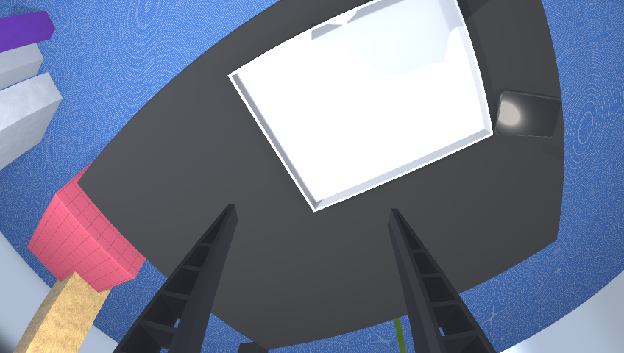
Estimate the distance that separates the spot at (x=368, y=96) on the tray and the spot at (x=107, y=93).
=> 137.1 cm.
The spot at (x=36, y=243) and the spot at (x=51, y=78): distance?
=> 94.1 cm.
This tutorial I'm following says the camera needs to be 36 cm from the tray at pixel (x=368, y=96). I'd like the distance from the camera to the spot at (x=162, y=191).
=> 43 cm.
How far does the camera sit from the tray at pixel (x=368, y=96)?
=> 34.1 cm.
